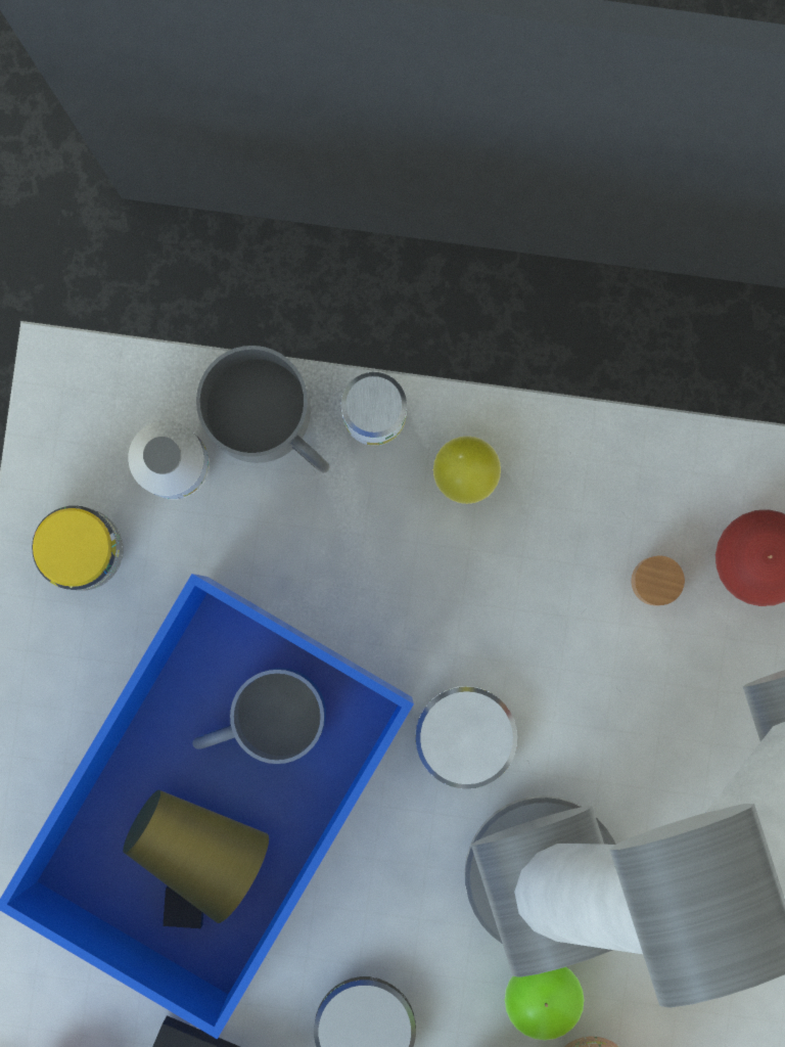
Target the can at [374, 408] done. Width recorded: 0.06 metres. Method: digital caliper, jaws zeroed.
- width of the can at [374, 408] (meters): 0.06
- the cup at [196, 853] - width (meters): 0.08
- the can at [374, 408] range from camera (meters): 3.03
